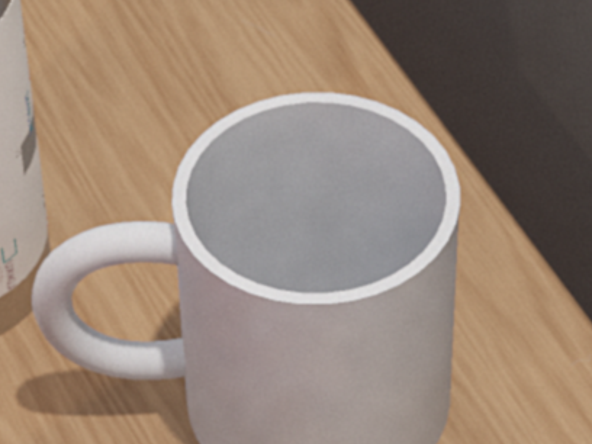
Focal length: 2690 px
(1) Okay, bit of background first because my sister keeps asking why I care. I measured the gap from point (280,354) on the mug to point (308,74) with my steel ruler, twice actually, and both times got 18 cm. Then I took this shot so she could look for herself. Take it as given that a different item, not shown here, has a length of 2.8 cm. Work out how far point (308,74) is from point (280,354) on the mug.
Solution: 18 cm
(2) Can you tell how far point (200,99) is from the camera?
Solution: roughly 85.7 cm
